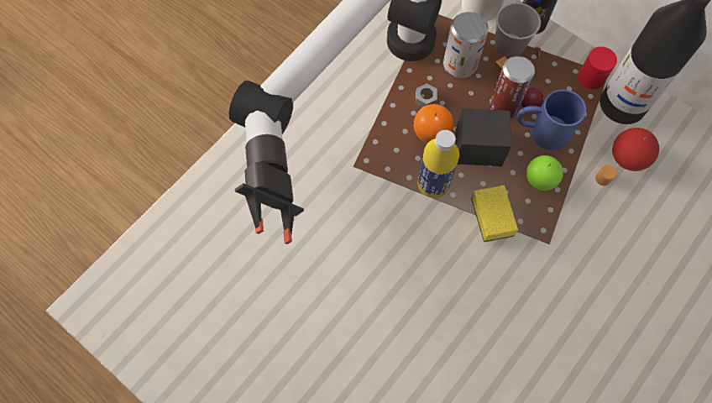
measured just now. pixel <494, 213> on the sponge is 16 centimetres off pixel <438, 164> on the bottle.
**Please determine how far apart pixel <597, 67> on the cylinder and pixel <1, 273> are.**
182.3 centimetres

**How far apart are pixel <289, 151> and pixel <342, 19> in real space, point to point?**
29.2 centimetres

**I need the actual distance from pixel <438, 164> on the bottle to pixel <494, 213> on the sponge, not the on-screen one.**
16 centimetres

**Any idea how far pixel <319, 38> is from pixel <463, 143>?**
32 centimetres

